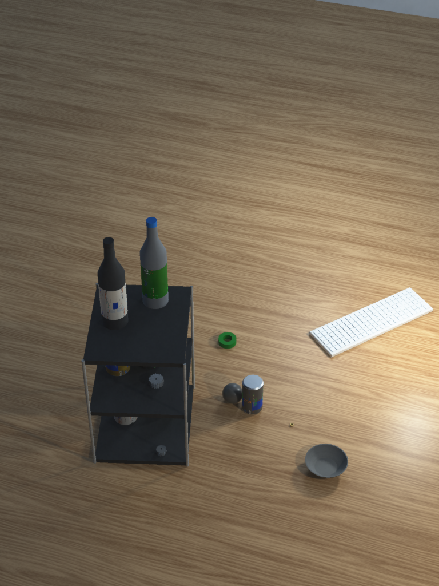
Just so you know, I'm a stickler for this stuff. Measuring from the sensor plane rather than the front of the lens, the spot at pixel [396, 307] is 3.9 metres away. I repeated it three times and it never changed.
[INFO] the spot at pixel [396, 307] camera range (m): 3.9
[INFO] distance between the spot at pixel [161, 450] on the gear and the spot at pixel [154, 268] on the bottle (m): 0.6
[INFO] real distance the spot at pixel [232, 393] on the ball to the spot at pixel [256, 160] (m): 1.33
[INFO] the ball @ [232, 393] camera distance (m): 3.55
